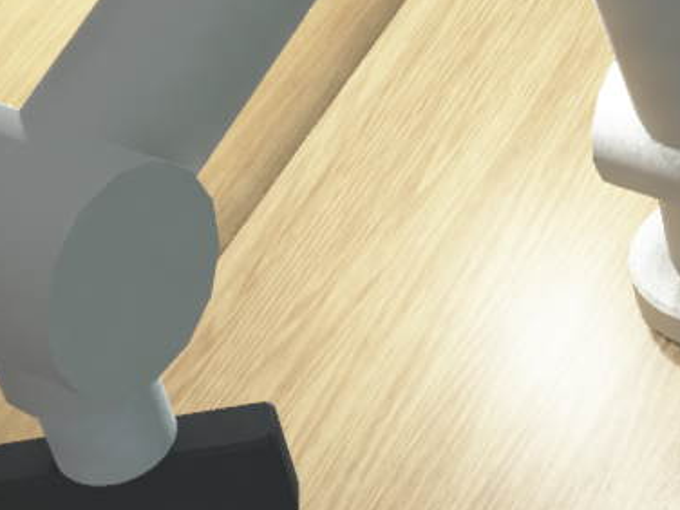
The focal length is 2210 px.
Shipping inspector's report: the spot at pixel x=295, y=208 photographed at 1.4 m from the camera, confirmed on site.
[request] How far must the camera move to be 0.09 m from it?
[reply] 1.31 m.
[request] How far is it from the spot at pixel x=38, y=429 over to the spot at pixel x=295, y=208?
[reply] 0.226 m.
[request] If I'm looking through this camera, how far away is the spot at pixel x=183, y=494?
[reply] 0.862 m.
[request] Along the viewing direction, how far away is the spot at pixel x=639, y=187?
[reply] 1.188 m.
